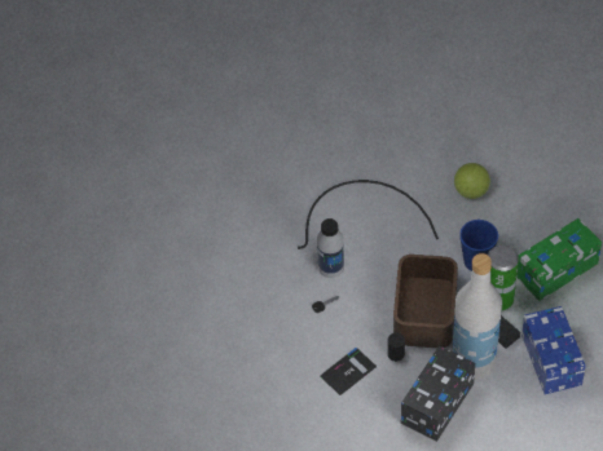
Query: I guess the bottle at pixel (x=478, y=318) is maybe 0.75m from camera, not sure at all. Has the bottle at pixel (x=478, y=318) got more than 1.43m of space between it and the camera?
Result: Yes.
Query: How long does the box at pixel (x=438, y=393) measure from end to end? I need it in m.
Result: 0.14m.
